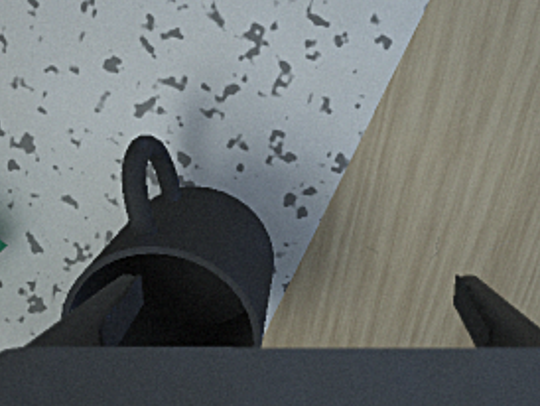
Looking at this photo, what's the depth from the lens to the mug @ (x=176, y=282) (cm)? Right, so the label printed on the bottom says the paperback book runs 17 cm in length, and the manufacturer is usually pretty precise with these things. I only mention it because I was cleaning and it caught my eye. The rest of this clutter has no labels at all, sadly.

32.8

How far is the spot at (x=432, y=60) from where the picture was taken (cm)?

28.7

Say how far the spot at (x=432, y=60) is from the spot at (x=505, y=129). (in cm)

5.2

